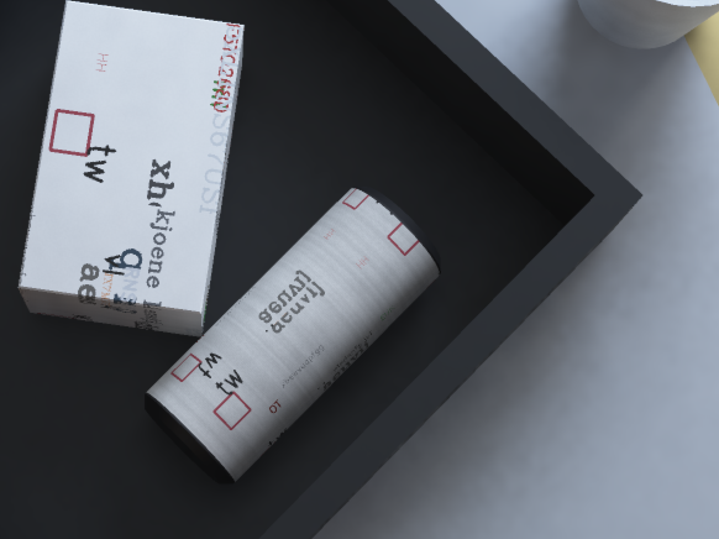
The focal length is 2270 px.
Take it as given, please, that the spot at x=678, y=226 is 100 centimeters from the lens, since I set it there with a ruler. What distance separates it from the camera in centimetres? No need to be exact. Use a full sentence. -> Seen from the camera, the spot at x=678, y=226 lies at a depth of 100 centimeters.
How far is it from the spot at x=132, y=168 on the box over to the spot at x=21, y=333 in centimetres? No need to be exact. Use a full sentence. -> From the spot at x=132, y=168 on the box to the spot at x=21, y=333 it is 10 centimeters.
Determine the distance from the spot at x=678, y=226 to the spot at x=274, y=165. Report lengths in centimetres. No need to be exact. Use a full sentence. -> The distance from the spot at x=678, y=226 to the spot at x=274, y=165 is 18 centimeters.
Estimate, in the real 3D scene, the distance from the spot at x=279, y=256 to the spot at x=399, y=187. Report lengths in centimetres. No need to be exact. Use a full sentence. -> The distance from the spot at x=279, y=256 to the spot at x=399, y=187 is 6 centimeters.
